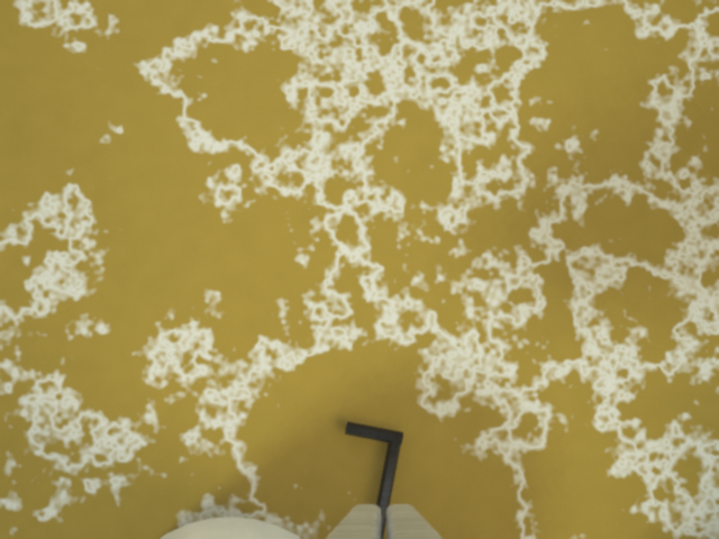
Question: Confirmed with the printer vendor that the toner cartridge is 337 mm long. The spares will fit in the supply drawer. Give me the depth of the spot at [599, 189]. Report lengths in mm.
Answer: 242 mm

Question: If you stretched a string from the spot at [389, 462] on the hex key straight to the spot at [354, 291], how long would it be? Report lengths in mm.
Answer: 57 mm

